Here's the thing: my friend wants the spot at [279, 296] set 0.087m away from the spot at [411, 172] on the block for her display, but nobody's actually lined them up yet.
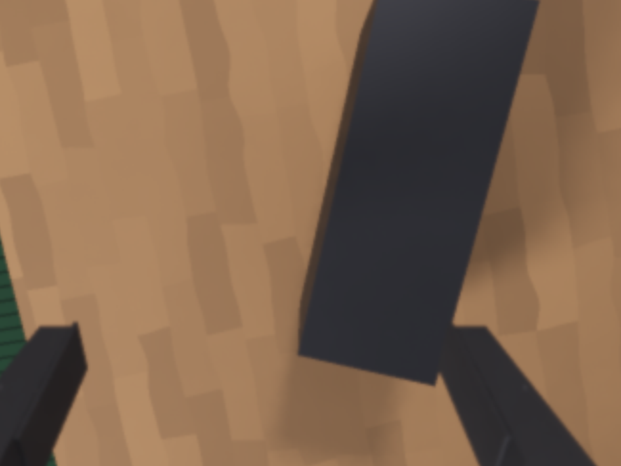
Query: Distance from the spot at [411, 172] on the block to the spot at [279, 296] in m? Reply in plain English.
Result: About 0.093 meters apart.
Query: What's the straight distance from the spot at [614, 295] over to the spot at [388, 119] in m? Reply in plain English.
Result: Straight line: 0.138 meters.
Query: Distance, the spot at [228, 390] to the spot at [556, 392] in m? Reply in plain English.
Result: They're about 0.141 meters apart.
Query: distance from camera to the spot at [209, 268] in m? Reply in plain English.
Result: Roughly 0.219 meters.
